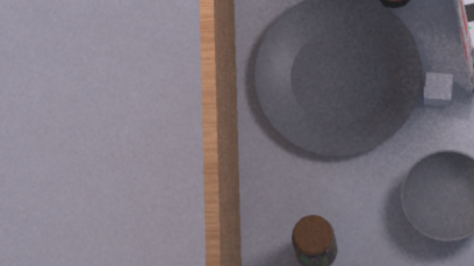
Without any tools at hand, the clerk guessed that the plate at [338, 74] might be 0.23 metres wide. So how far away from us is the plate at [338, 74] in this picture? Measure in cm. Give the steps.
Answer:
Real size ≈ 25.3 cm
Edge pixels: (280, 132), (396, 16)
Size in the image = √((396 - 280)² + (132 - 16)²) = 164 px
Focal length ≈ 3270 px
Depth = focal length × real size / size in the image = 3270 × 25.3 / 164 = 504.5 cm
